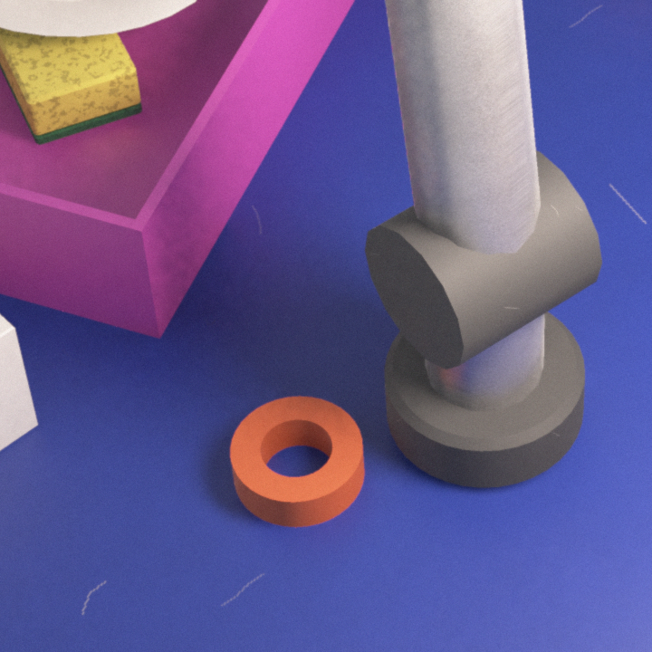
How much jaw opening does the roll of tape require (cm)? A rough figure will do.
Approx. 6 cm

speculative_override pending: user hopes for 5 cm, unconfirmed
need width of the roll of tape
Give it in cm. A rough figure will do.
Approx. 6 cm

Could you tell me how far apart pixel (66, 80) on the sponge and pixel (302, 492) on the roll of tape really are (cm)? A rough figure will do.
Approx. 27 cm

